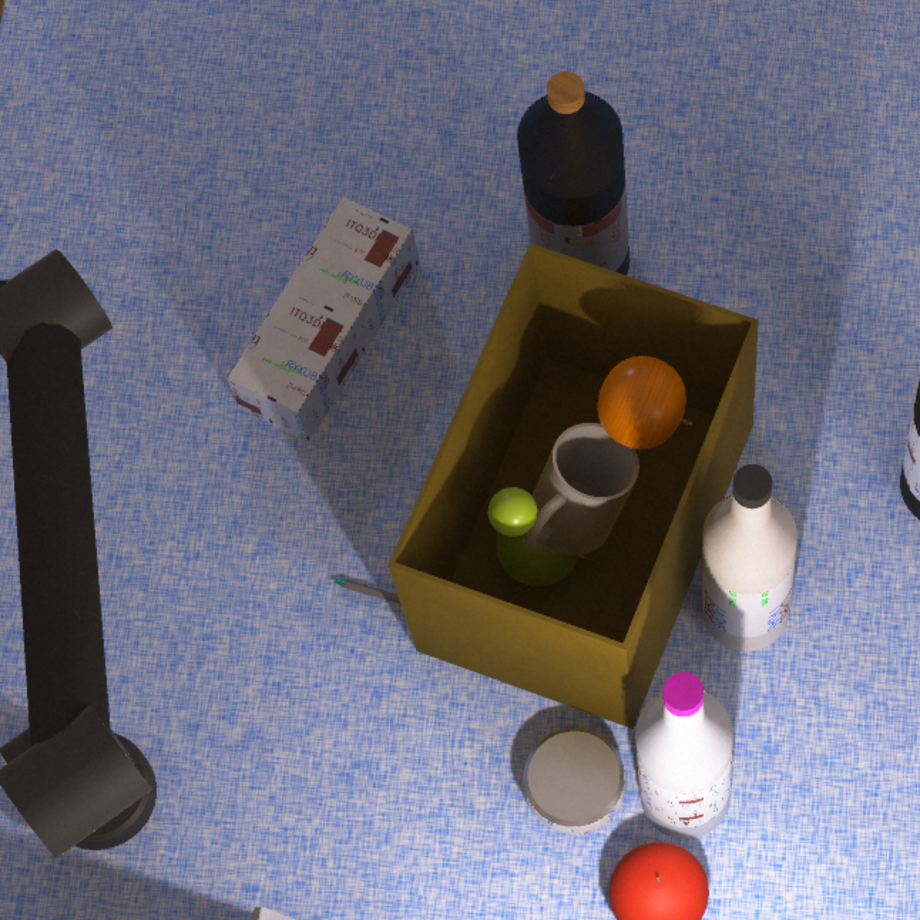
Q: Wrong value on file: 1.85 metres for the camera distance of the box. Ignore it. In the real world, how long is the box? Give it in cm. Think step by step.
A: Distance from the camera ≈ 228.9 cm
Edges: (262, 419), (387, 218)
Span in the image = √((387 - 262)² + (419 - 218)²) = 237 px
Focal length ≈ 2580 px
True span = distance from the camera · span in the image / focal length = 228.9 · 237 / 2580 = 21.0 cm
